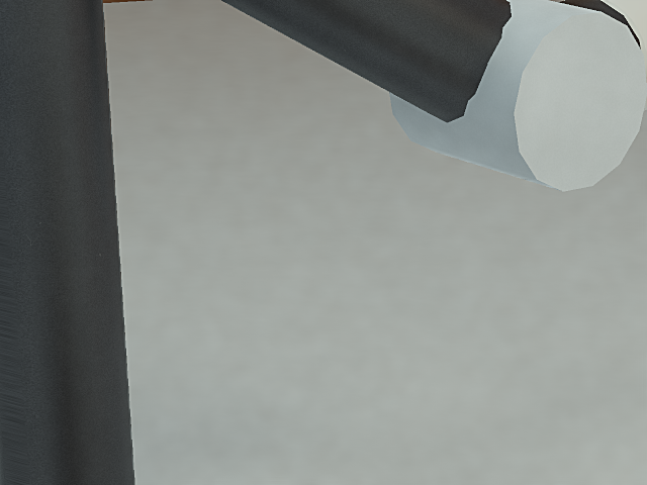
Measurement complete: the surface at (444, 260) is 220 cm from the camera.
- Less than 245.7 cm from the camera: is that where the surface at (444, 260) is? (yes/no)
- Yes.
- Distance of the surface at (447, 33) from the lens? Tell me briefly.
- Depth: 110.6 cm.
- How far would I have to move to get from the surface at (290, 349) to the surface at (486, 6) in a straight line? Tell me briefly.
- 84.1 cm
